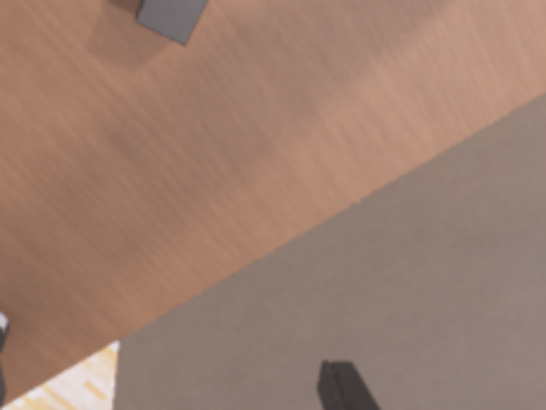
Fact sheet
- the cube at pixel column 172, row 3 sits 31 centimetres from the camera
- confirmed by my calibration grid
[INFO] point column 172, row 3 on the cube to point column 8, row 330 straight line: 33 centimetres
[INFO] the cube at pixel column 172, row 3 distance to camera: 31 centimetres
